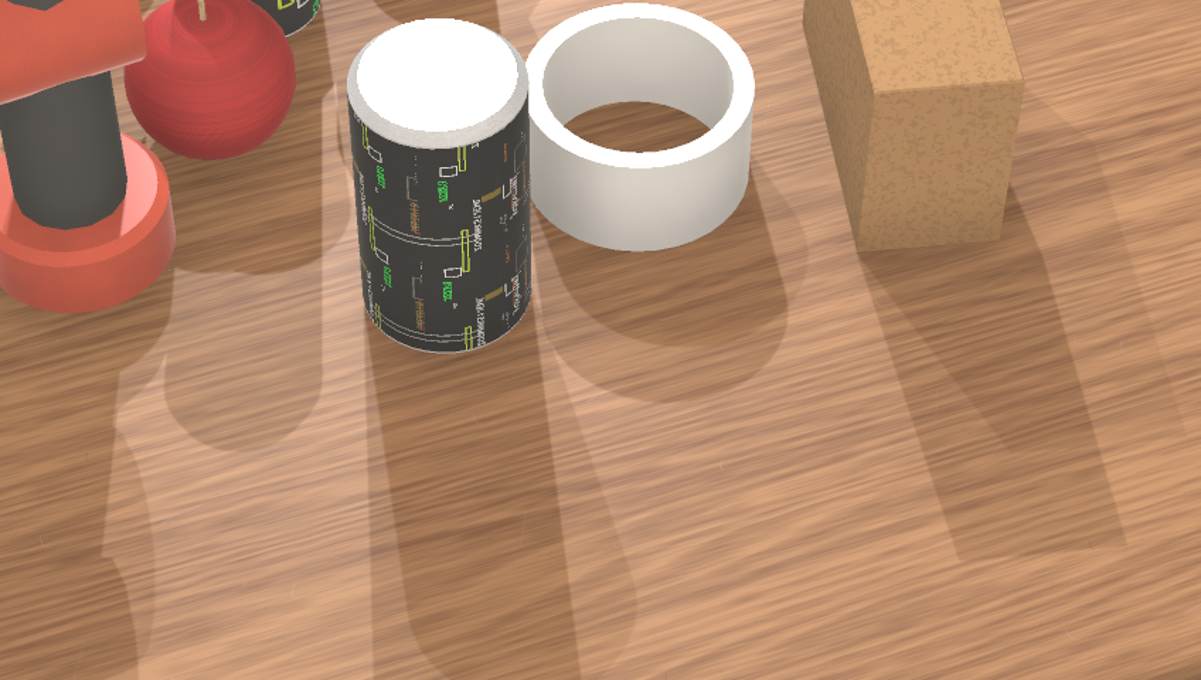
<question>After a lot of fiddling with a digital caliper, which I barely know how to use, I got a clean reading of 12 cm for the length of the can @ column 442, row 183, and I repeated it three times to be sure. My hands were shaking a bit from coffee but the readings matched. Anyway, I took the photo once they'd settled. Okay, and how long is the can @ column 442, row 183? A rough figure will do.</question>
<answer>12 cm.</answer>
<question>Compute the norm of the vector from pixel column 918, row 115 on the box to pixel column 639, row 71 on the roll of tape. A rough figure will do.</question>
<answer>13 cm.</answer>
